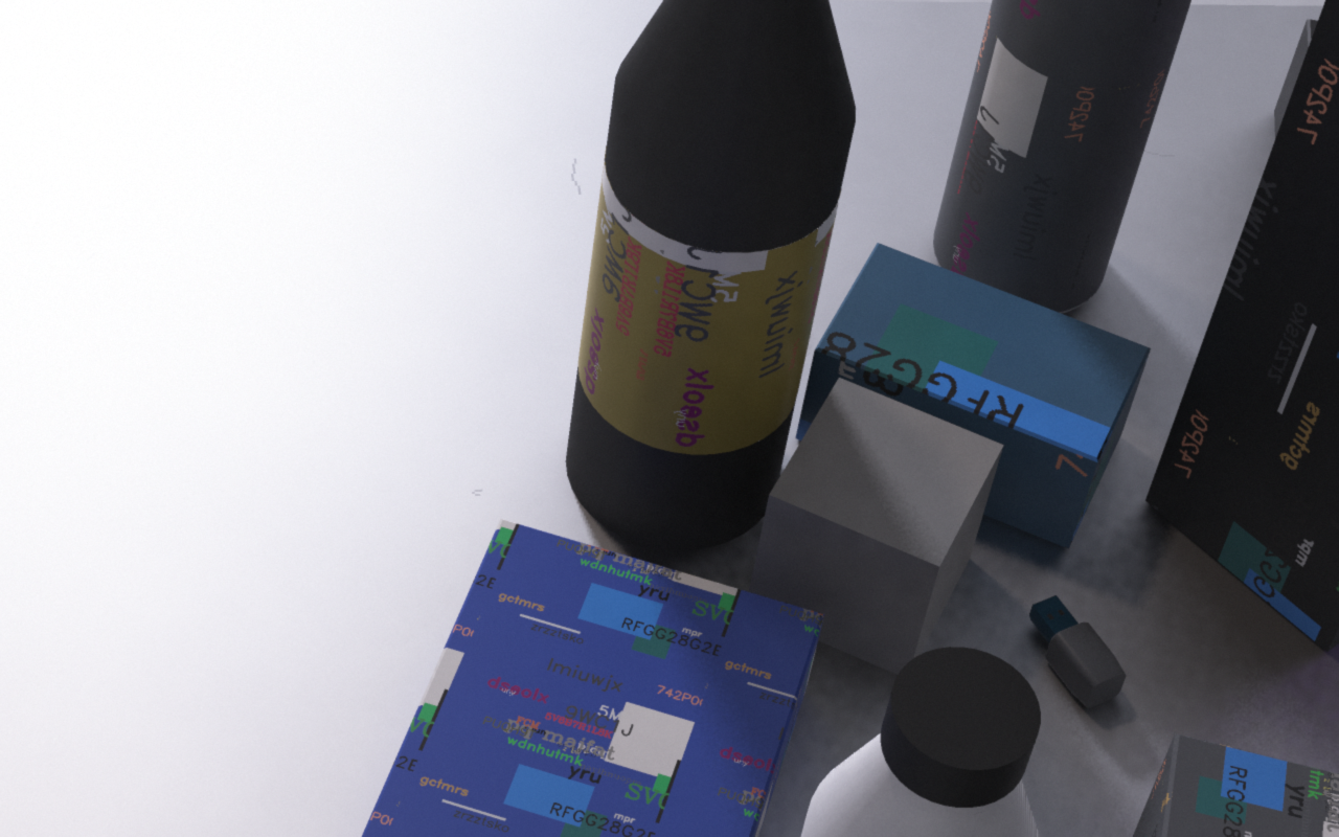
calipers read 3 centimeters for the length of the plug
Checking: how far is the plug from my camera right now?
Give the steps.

Actual span ≈ 3.0 cm, as given
Endpoints: (1038, 603), (1111, 697)
Span in pixels = √((1111 − 1038)² + (697 − 603)²) = 119 px
Focal length ≈ 2900 px
Depth = focal length × actual span ÷ span in pixels = 2900 × 3.0 ÷ 119 = 73.1 cm
